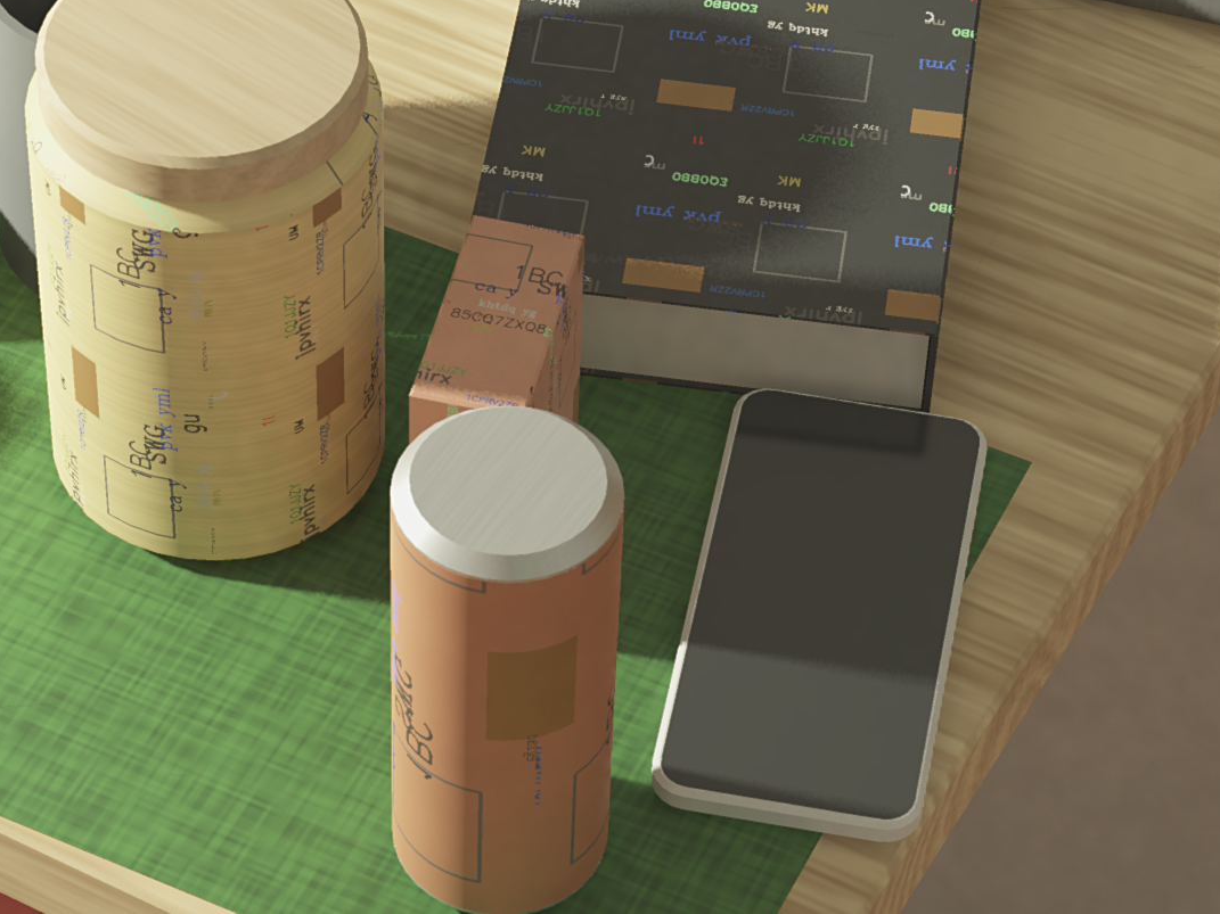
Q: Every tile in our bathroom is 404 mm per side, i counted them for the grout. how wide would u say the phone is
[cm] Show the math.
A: Distance ≈ 122.4 cm
Edge pixels: (693, 590), (953, 637)
Apparent size = sqrt((953 - 693)^2 + (637 - 590)^2) = 264 px
Focal length ≈ 4780 px
Real size = distance * apparent size / focal length = 122.4 * 264 / 4780 = 6.8 cm
